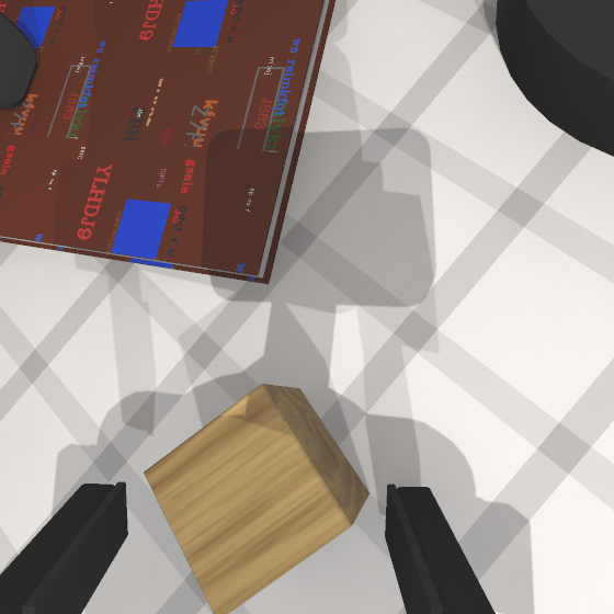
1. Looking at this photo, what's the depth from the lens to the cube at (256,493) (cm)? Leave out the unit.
9.1
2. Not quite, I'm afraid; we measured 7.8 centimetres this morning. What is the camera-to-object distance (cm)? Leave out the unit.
7.8
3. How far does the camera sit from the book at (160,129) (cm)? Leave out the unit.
12.6
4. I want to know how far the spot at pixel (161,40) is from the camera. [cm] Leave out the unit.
13.4
